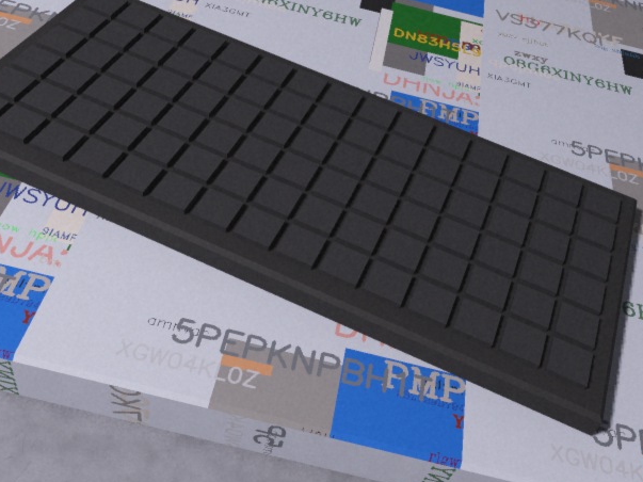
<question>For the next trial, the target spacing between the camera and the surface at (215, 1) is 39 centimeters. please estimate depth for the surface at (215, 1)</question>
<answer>The surface at (215, 1) sits about 42.9 centimeters away.</answer>
